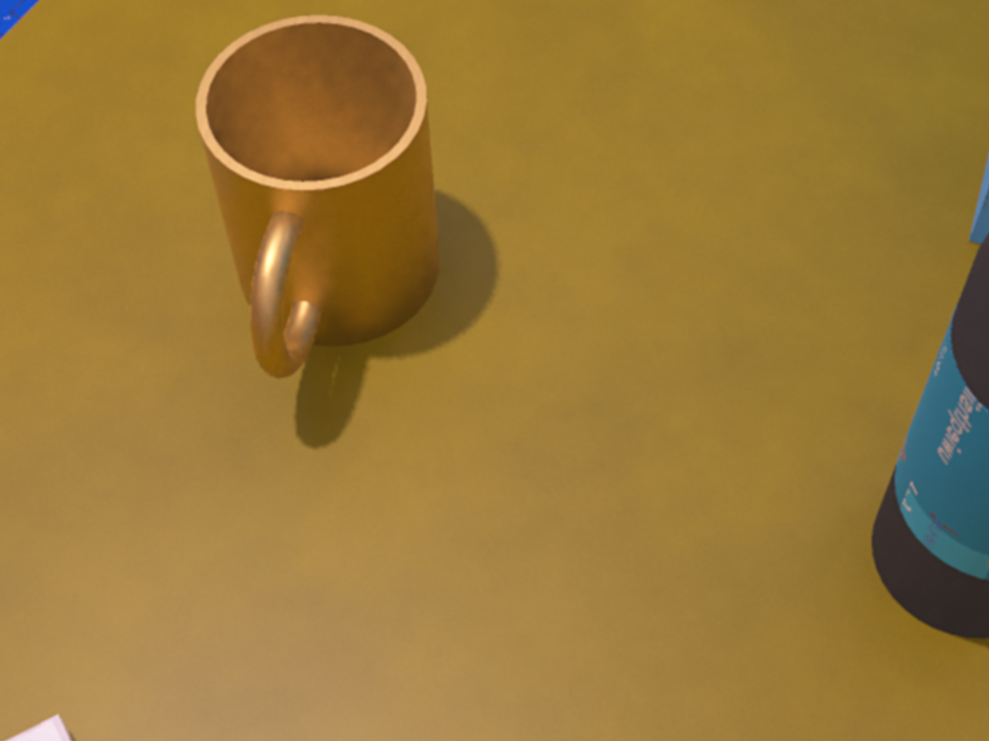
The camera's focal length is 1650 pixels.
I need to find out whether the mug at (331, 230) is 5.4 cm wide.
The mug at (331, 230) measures 6.7 cm across.
